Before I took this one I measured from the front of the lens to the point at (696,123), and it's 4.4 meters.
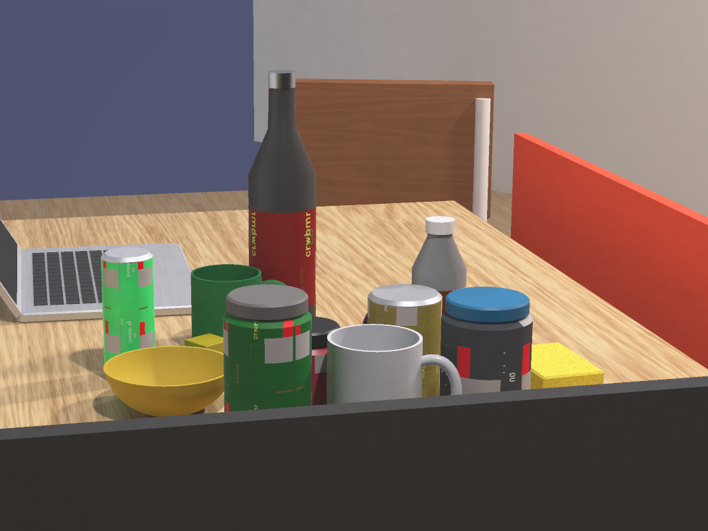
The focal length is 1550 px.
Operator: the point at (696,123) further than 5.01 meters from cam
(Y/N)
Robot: N
